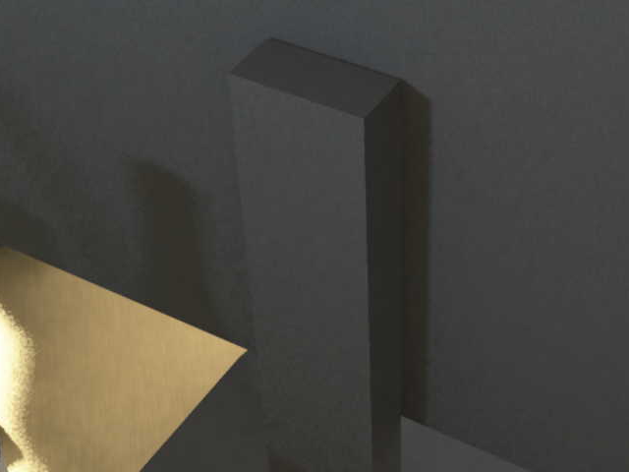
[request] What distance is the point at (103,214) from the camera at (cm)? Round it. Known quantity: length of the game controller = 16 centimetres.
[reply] 62 centimetres
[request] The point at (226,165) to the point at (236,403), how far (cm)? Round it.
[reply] 21 centimetres
